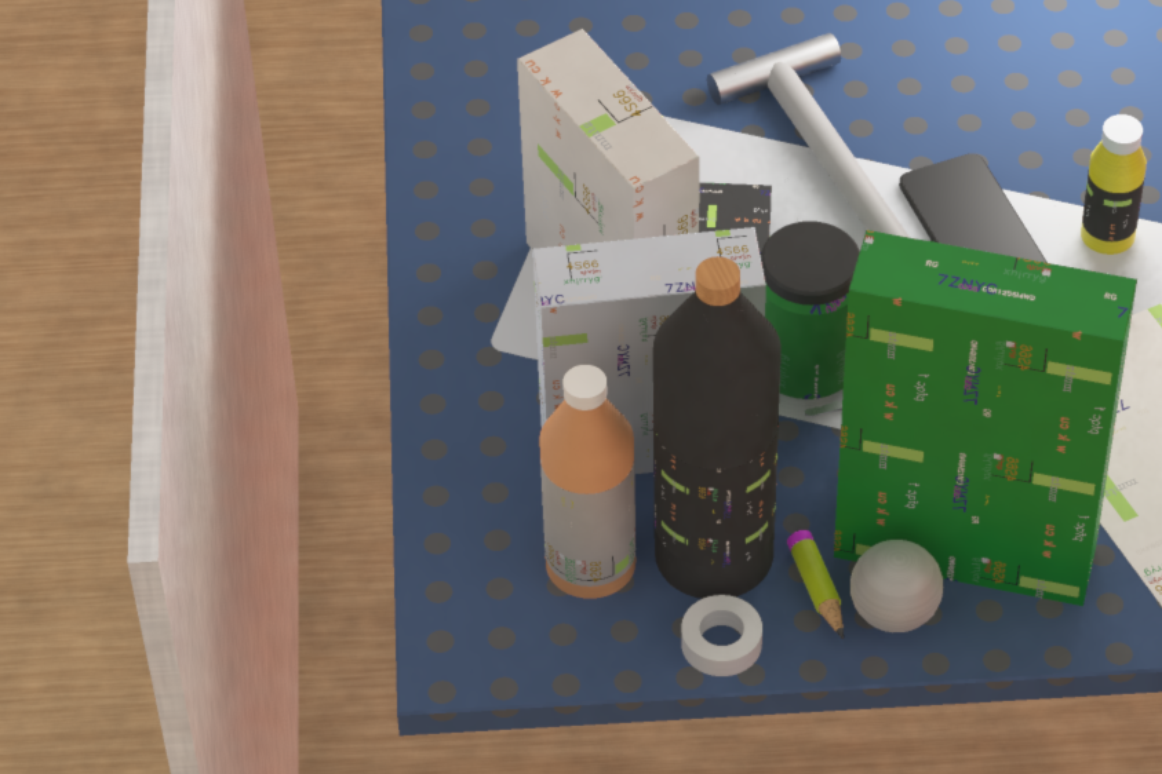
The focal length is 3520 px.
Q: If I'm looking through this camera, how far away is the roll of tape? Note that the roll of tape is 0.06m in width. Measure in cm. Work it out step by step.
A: Physical span = 6.0 cm (as stated)
Edges: (681, 635), (761, 635)
Apparent span = 761 - 681 = 80 px
Distance = focal length · physical span / apparent span = 3520 · 6.0 / 80 = 264.0 cm
